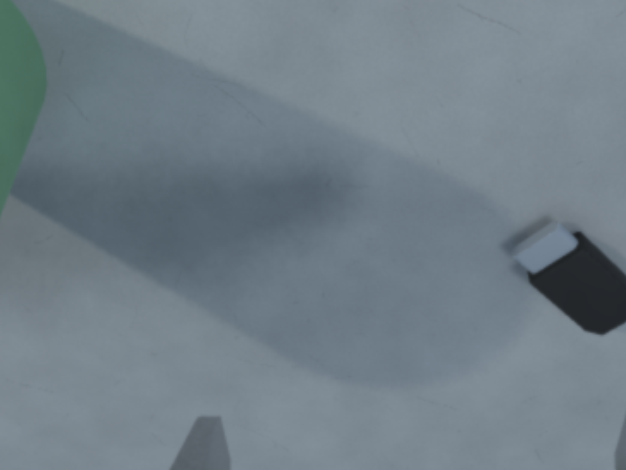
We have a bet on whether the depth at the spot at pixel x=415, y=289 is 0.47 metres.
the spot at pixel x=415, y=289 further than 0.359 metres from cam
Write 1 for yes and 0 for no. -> 0
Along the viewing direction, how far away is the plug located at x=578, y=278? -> I'd estimate 0.227 metres.
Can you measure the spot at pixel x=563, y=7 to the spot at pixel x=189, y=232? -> I'd say 0.127 metres.
